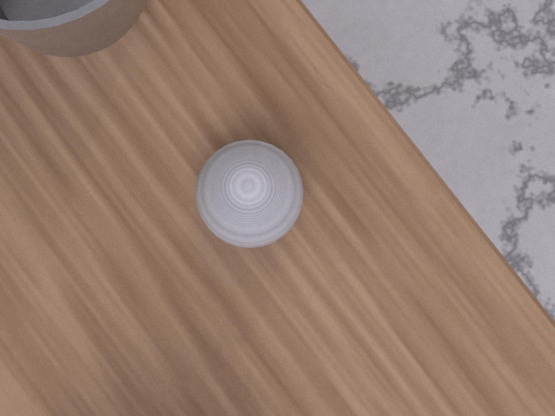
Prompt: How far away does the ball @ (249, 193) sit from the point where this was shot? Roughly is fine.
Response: 45 cm or so.

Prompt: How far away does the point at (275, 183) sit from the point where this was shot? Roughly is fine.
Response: The camera is 45 cm from the point at (275, 183).

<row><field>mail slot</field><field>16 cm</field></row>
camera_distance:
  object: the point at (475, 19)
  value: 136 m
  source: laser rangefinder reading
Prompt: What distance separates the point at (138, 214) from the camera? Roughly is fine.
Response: I'd say 49 cm.

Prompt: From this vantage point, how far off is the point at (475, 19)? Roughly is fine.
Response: I think there's been a mix-up: it looks like 136 cm, not 136 m.

